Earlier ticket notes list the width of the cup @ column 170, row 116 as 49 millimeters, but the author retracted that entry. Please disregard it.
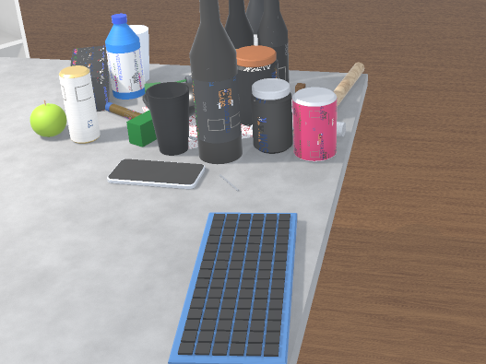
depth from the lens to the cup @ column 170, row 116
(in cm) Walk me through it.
Actual span ~ 6.0 cm
Edges: (152, 118), (188, 118)
Span in the image = 188 - 152 = 36 px
Focal length ~ 710 px
Distance from the camera = focal length * actual span / span in the image = 710 * 6.0 / 36 = 118.3 cm
